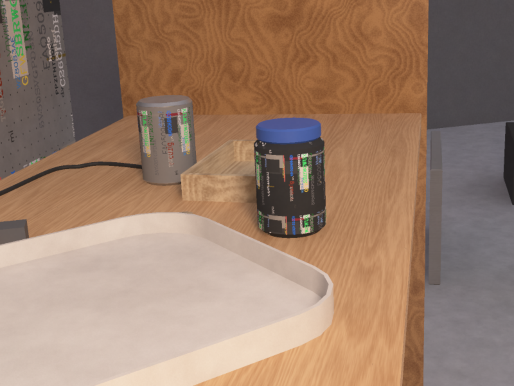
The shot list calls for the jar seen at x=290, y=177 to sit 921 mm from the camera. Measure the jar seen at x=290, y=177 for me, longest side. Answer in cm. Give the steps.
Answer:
Depth ≈ 80.0 cm
Edge pixels: (288, 117), (291, 237)
Apparent size = √((291 - 288)² + (237 - 117)²) = 120 px
Focal length ≈ 770 px
Real size = depth × apparent size / focal length = 80.0 × 120 / 770 = 12.5 cm
